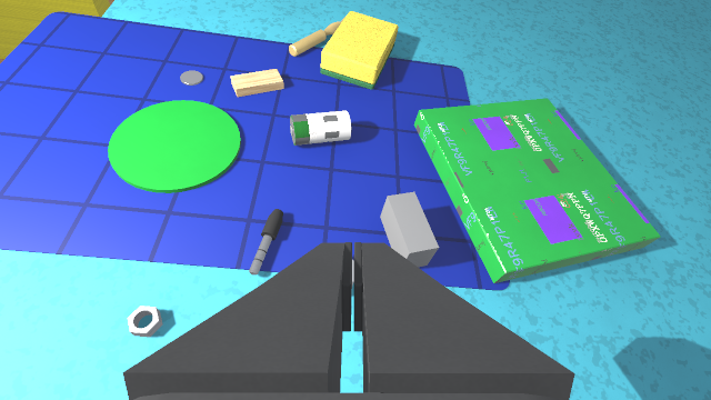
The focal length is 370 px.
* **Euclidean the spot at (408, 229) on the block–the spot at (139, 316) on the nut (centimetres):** 18
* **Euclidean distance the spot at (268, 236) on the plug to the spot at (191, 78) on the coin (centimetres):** 19.7
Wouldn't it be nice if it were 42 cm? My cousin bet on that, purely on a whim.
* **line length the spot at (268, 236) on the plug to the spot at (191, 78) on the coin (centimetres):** 19.7
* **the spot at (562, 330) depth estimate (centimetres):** 26.2
